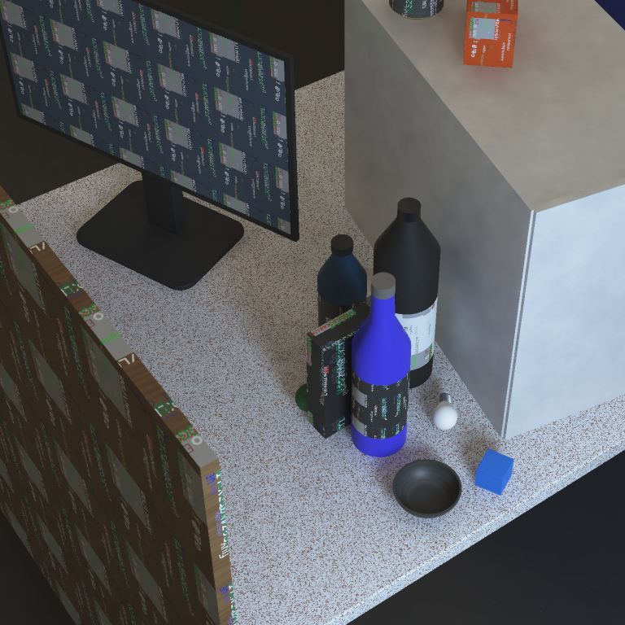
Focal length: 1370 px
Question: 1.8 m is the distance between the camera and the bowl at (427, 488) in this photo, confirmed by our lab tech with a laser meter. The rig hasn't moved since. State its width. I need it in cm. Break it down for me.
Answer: Depth ≈ 180.0 cm (given)
Opposite edges: (404, 465), (449, 510)
Size in the image = √((449 - 404)² + (510 - 465)²) = 64 px
Actual size = depth × size in the image / focal length = 180.0 × 64 / 1370 = 8.4 cm
